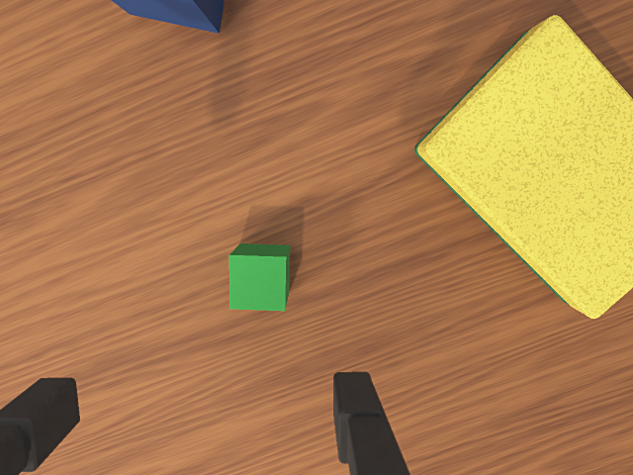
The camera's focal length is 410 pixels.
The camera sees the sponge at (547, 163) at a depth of 17 cm.
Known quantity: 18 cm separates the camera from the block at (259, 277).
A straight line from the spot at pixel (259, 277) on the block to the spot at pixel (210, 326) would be 5 cm long.
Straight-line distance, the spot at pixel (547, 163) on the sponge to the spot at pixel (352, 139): 8 cm.
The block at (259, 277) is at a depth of 18 cm.
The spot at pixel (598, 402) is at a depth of 22 cm.
